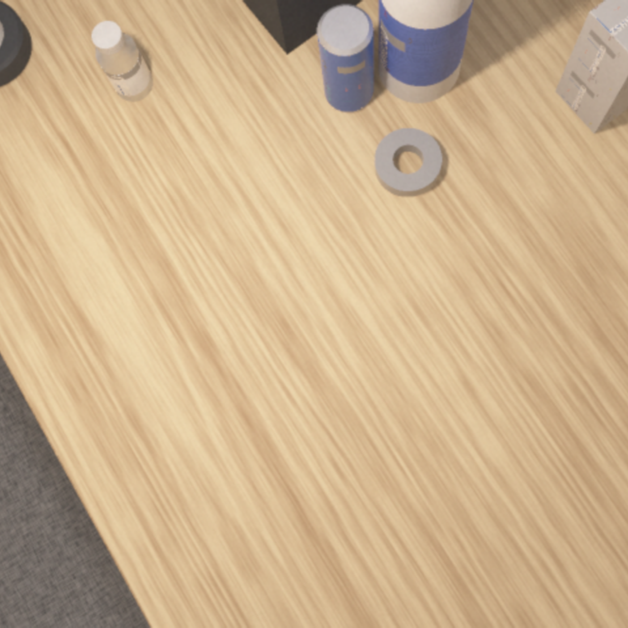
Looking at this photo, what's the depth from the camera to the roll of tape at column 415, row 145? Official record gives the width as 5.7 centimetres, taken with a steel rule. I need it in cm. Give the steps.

Actual span = 5.7 cm (your figure)
Edges: (374, 162), (441, 162)
Apparent span = 441 - 374 = 67 px
Focal length ≈ 910 px
Depth = focal length · actual span / apparent span = 910 · 5.7 / 67 = 77.4 cm
